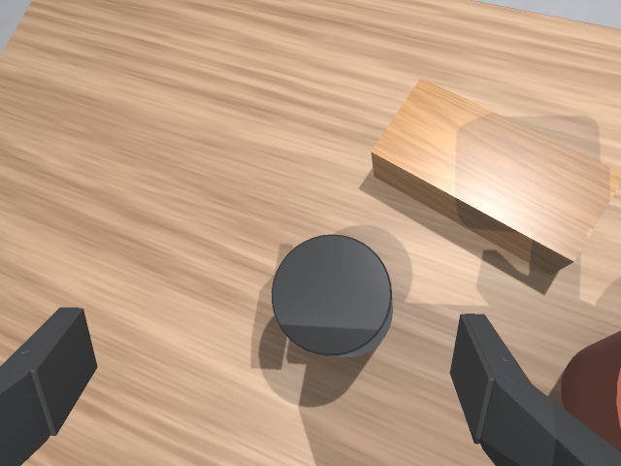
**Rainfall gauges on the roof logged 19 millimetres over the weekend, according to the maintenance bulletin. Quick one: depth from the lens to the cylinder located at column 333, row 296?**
roughly 198 millimetres

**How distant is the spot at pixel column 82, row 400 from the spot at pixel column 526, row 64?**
roughly 323 millimetres

